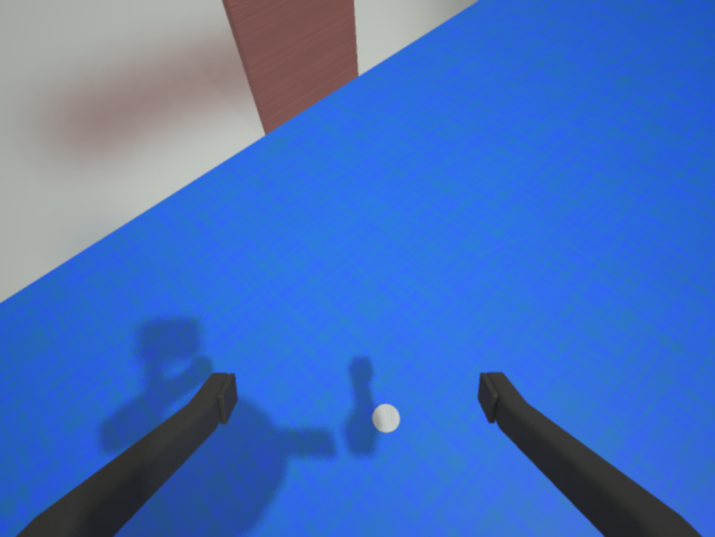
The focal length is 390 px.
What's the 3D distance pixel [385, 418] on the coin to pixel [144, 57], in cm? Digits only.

231.7

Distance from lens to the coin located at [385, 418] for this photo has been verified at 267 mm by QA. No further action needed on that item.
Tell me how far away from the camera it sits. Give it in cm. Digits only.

26.7

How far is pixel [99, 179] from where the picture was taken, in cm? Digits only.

153.5

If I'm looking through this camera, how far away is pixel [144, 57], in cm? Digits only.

196.1

